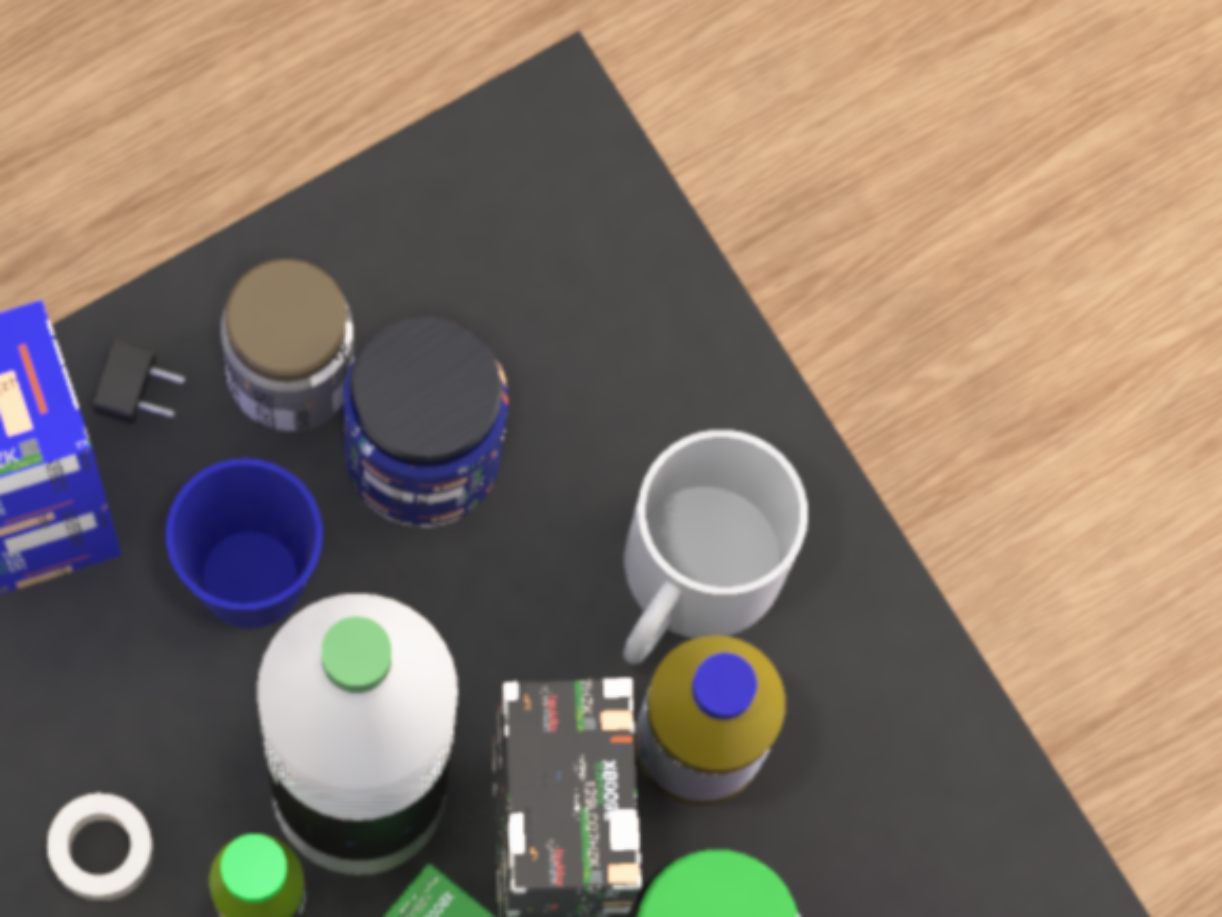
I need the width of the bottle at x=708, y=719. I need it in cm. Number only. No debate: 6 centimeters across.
6
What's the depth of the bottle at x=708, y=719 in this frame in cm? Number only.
158
